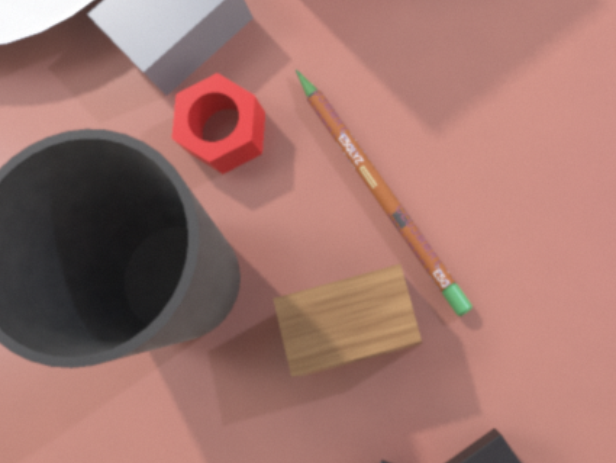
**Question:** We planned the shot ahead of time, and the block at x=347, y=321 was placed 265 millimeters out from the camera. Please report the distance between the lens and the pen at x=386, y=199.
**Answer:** about 298 millimeters

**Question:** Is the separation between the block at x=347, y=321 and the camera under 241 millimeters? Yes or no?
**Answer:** no

